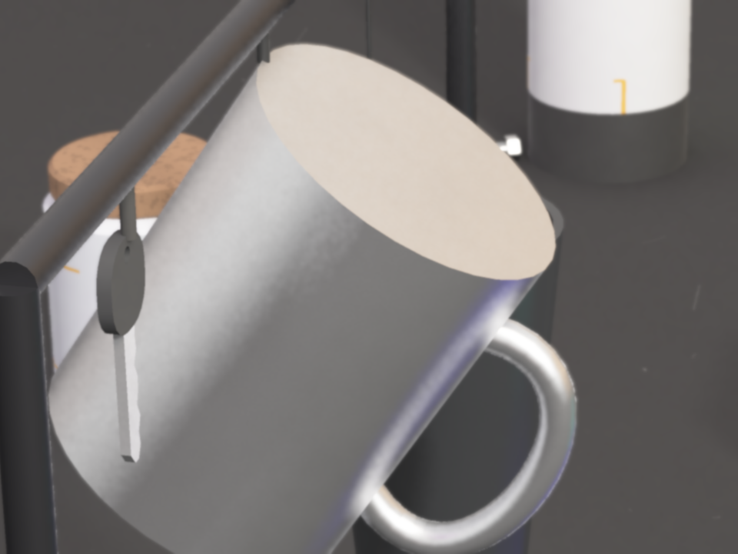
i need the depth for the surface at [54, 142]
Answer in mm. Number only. 1649
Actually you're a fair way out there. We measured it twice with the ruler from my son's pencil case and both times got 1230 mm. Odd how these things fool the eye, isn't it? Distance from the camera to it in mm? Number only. 1230
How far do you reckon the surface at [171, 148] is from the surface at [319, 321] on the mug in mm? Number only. 428
